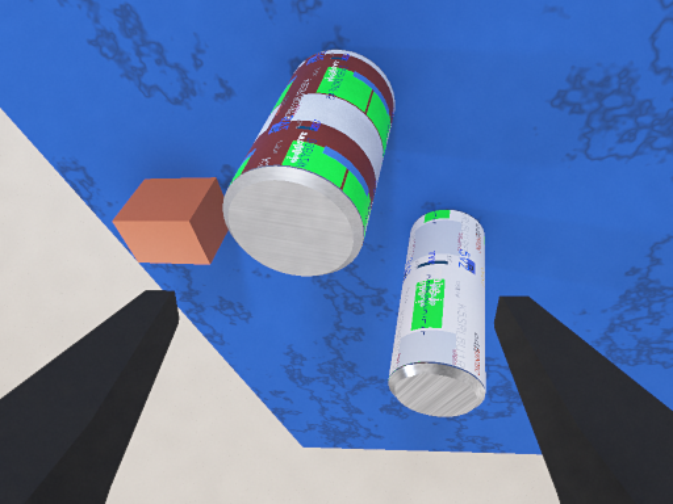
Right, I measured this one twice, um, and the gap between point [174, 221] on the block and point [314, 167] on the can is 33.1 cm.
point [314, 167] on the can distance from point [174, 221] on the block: 33.1 cm
